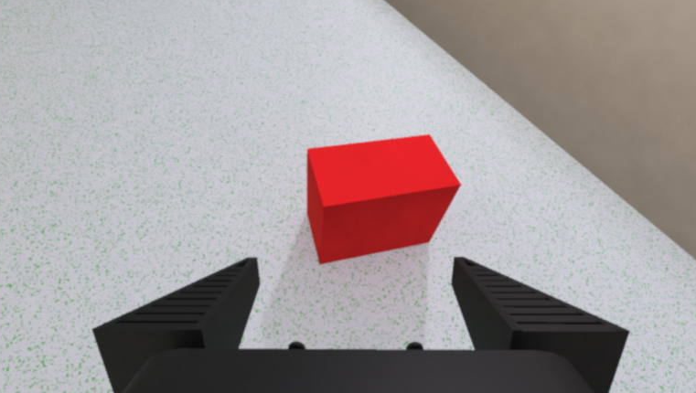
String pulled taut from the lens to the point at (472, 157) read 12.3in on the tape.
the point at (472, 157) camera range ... 12.3in.
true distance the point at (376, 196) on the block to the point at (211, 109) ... 8.4in.
